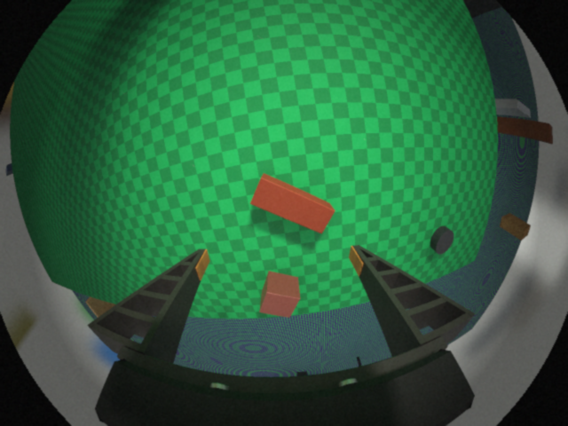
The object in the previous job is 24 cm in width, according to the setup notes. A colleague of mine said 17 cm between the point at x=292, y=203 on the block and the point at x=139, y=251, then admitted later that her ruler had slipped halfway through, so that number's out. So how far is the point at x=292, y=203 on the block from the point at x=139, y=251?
25 cm
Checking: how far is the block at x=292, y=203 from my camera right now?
17.6 cm
